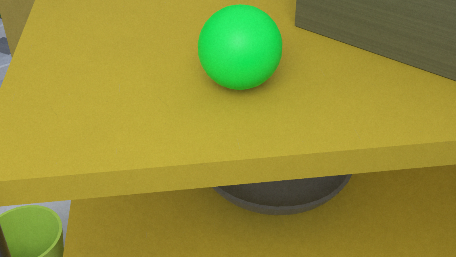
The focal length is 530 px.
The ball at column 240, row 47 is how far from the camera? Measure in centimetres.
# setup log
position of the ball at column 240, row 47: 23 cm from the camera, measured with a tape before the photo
The stated value is 23cm.
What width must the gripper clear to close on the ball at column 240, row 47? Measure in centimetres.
3.8cm
